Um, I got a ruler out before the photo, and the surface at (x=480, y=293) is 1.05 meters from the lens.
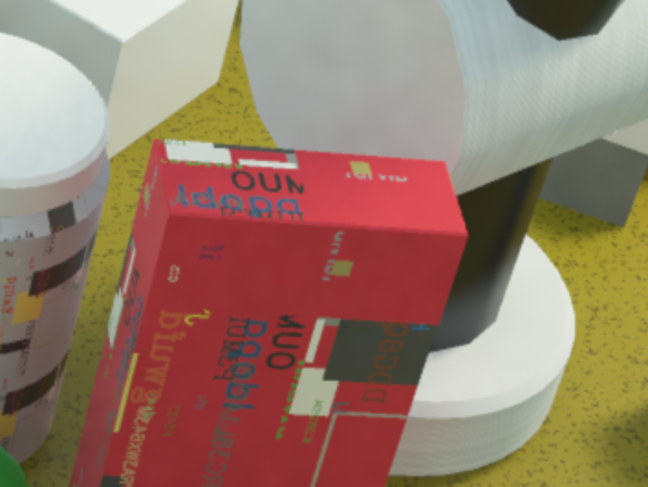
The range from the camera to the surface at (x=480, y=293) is 1.05 meters.
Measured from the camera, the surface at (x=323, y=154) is 0.92 meters away.
